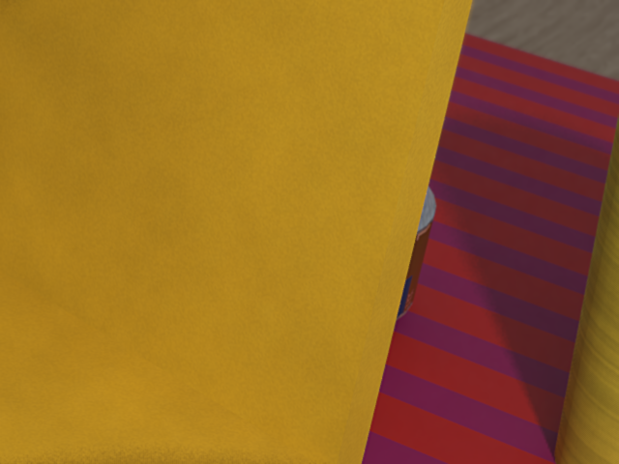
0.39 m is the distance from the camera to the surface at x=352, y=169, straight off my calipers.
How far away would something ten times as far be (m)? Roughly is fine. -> 3.9 m
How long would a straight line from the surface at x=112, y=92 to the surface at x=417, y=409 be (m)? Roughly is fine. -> 0.15 m
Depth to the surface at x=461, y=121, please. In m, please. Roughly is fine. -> 0.76 m
